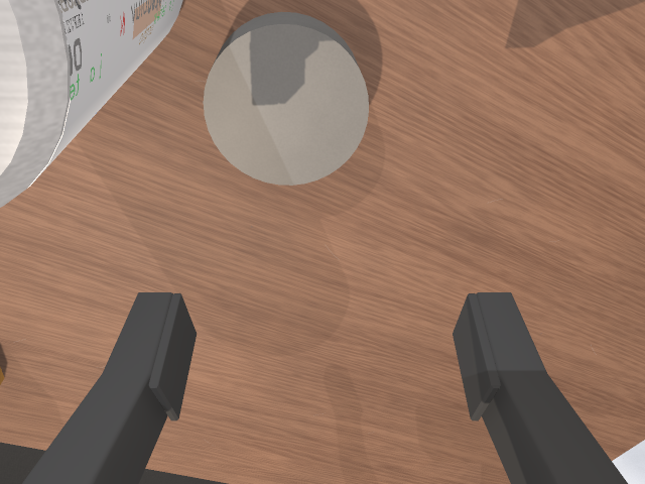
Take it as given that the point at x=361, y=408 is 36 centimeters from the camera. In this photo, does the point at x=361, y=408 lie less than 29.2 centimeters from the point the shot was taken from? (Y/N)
N.
